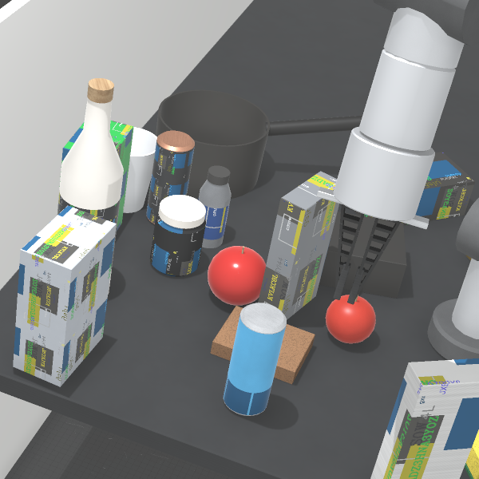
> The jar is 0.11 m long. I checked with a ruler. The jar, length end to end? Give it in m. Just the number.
0.11
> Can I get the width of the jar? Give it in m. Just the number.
0.07
